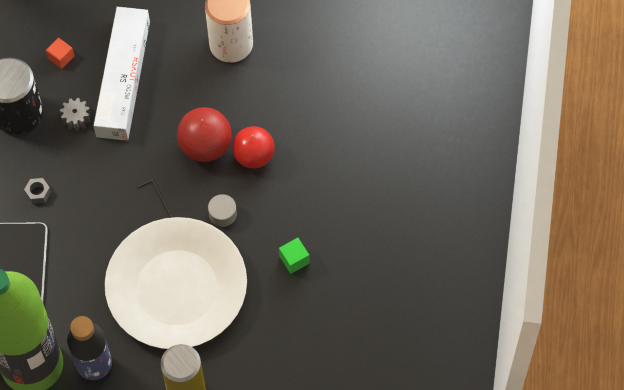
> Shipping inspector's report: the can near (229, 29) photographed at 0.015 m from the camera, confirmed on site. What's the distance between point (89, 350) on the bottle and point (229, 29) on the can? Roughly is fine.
0.5 m
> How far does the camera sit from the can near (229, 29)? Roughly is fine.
I think there's been a mix-up: it looks like 2.7 m, not 0.015 m.
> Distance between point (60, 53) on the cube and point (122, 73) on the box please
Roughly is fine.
0.1 m
